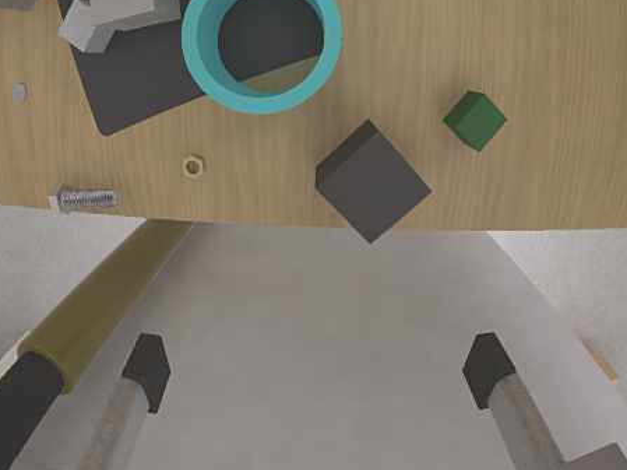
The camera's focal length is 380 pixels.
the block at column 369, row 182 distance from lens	22.3 cm
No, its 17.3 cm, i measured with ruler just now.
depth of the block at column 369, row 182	17.3 cm
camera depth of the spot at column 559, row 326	45.7 cm
